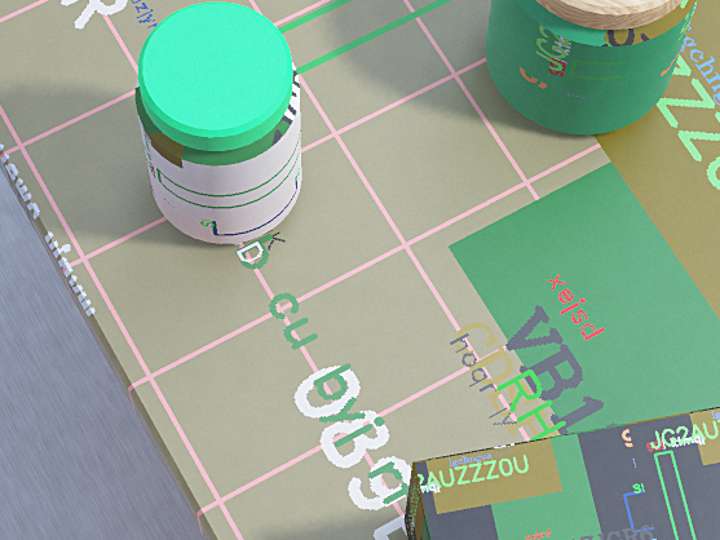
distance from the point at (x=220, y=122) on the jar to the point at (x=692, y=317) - 0.211 m
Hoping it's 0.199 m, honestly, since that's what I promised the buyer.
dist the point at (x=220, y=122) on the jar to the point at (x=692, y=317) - 0.211 m
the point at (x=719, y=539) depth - 0.641 m
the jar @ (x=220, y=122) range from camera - 0.677 m
